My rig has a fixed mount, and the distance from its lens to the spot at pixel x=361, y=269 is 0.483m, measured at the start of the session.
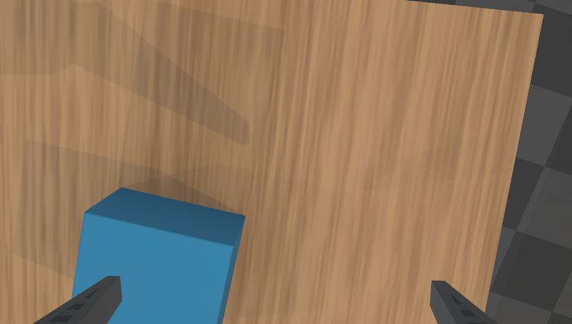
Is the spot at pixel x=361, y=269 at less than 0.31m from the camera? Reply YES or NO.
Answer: NO
